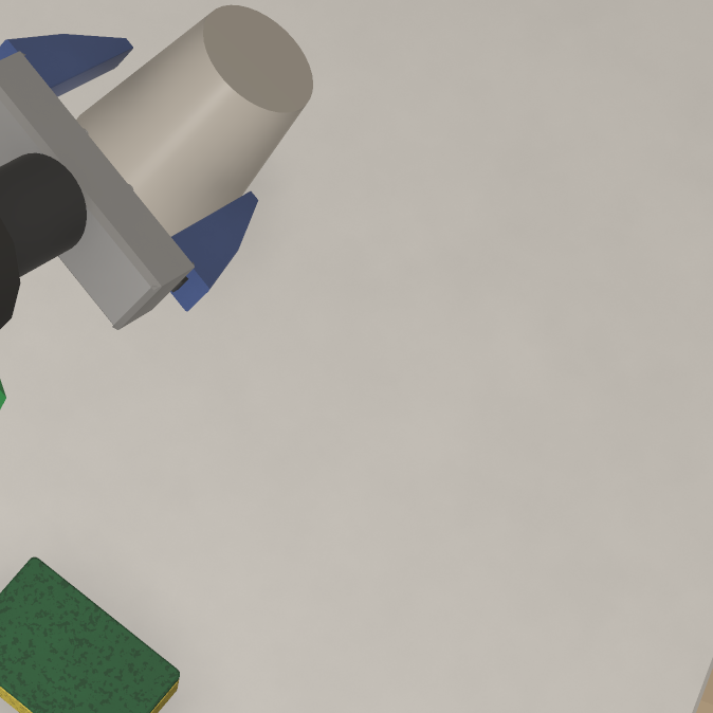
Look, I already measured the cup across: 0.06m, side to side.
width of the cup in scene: 0.06m.
